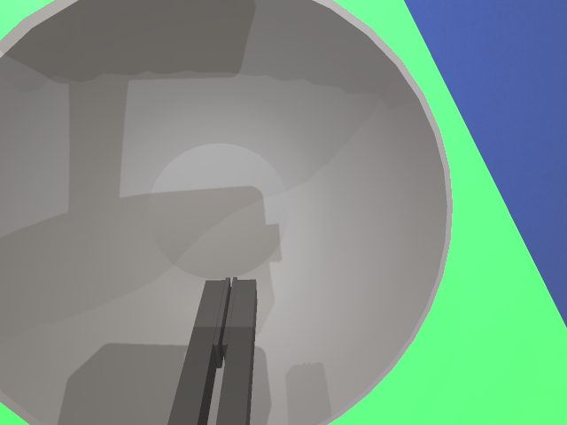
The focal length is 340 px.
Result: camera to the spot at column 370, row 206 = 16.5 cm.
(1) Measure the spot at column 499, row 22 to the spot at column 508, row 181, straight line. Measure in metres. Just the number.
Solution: 0.417
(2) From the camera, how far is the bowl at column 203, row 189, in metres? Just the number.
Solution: 0.168
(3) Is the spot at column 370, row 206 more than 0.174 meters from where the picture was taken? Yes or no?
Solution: No.
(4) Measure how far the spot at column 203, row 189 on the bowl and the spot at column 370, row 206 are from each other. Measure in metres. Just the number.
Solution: 0.083
